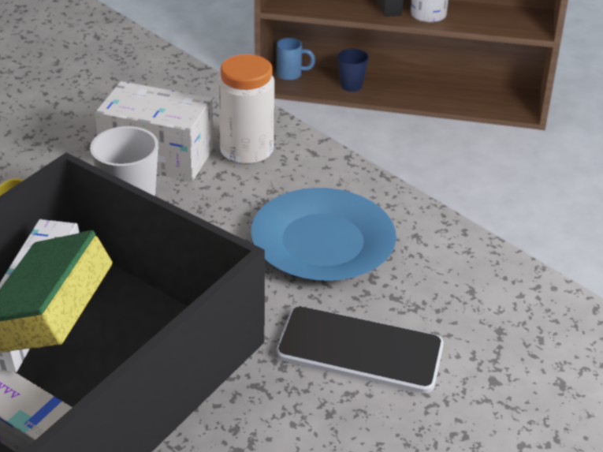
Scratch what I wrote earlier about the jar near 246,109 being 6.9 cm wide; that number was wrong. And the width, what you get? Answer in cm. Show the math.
Depth ≈ 128.4 cm
Edge pixels: (219, 109), (273, 109)
Span in pixels = 273 − 219 = 54 px
Focal length ≈ 1090 px
Actual span = depth × span in pixels / focal length = 128.4 × 54 / 1090 = 6.4 cm
